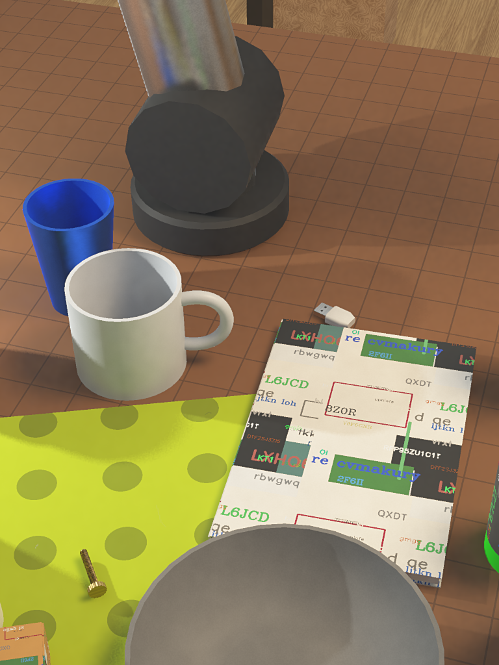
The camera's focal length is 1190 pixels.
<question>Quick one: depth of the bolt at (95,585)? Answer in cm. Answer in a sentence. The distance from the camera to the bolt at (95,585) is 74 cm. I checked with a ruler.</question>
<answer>The z-distance from the camera to the bolt at (95,585) is 74 cm.</answer>
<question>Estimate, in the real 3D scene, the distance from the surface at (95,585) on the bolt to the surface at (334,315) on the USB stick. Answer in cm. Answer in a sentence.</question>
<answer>Taking depth into account, the surface at (95,585) on the bolt and the surface at (334,315) on the USB stick are 30.5 cm apart.</answer>
